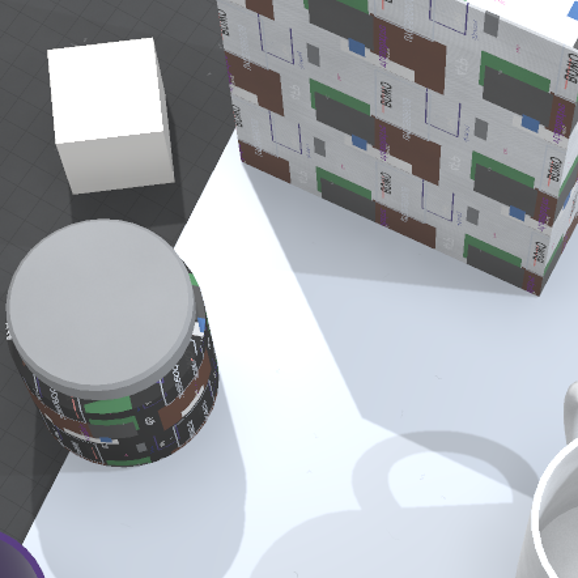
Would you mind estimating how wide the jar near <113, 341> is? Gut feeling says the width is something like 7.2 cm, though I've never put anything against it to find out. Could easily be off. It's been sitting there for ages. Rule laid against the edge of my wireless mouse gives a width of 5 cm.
8.7 cm
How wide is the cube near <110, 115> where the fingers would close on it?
5.4 cm
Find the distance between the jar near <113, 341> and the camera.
81.2 cm
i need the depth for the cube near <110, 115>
90 cm
